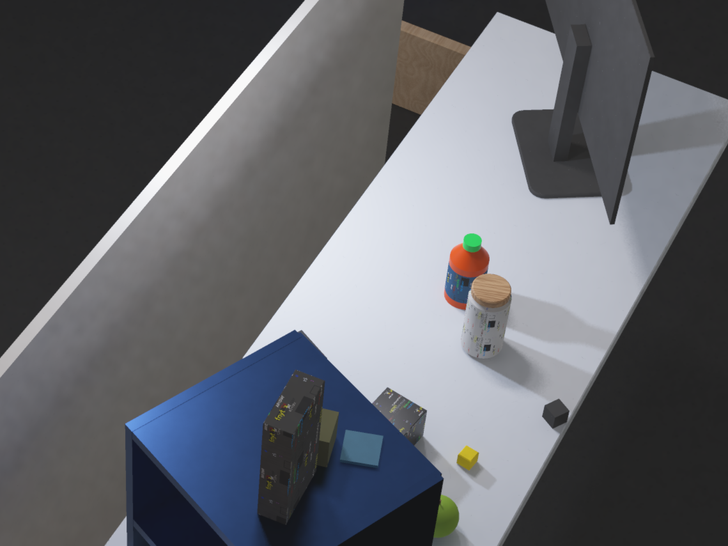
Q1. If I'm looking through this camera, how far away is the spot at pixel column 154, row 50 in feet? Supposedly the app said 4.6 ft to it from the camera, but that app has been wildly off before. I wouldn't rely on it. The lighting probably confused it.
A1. 16.6 ft

